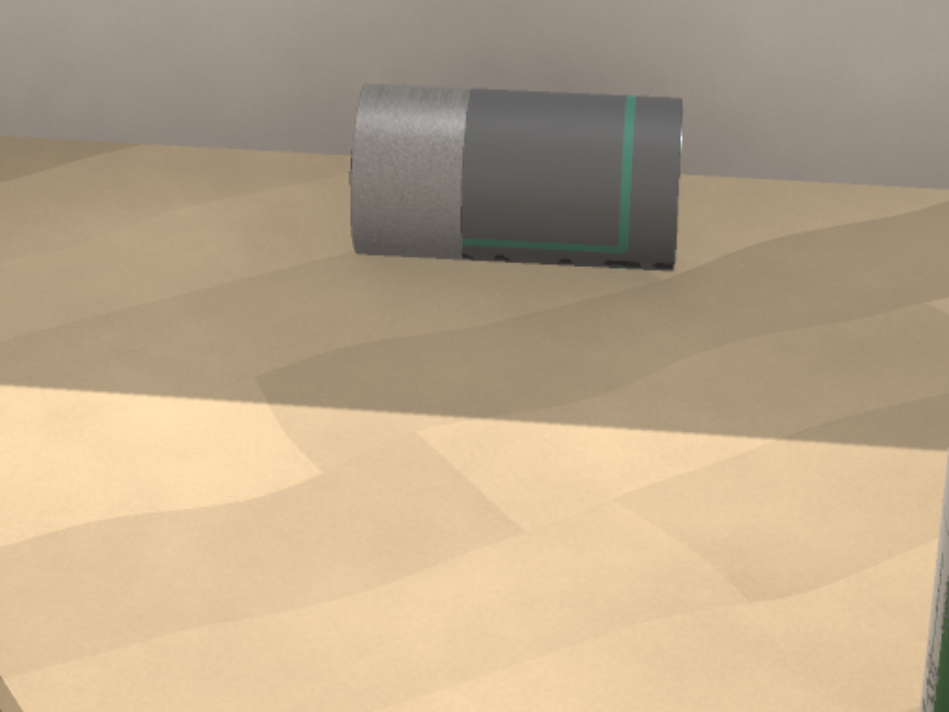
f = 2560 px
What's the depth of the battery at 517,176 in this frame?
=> Roughly 473 millimeters
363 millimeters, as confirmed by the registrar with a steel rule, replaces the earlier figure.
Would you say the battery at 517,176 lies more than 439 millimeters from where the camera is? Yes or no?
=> No
